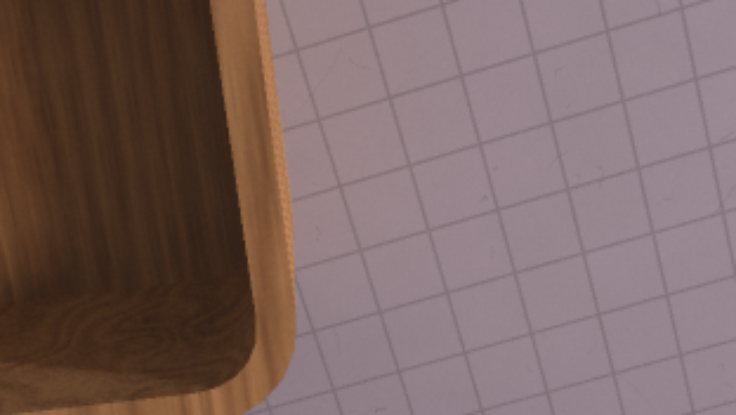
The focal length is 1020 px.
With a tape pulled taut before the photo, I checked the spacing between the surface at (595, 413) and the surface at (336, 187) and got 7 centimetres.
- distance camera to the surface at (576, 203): 19 centimetres
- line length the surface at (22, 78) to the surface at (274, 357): 7 centimetres
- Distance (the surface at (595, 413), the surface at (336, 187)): 7 centimetres
